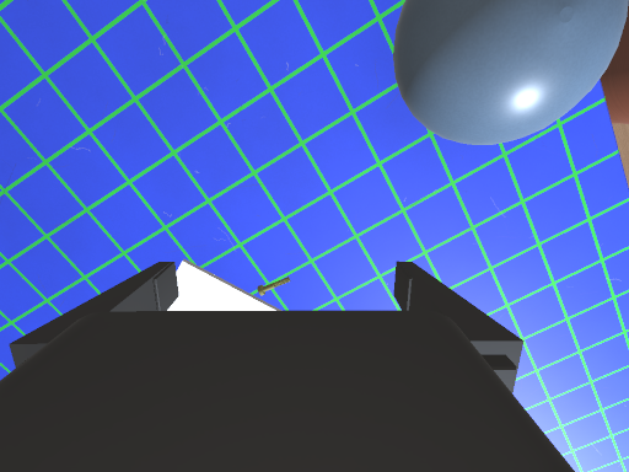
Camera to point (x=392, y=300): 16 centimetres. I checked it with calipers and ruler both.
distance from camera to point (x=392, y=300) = 16 centimetres
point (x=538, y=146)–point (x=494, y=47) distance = 8 centimetres
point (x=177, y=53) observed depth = 12 centimetres
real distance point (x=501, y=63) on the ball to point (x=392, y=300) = 11 centimetres
